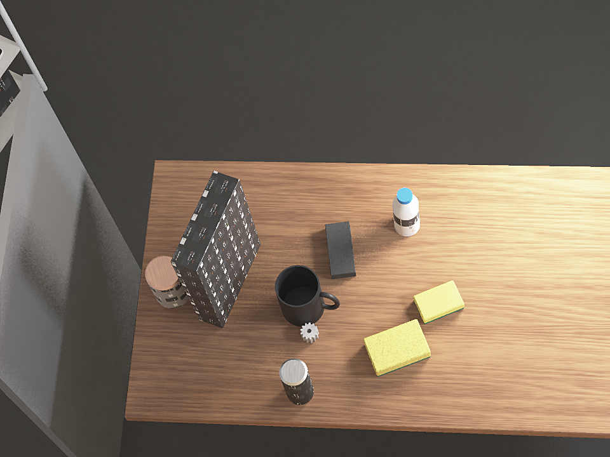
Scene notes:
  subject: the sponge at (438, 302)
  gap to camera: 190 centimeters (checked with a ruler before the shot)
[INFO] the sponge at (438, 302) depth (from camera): 190 centimeters
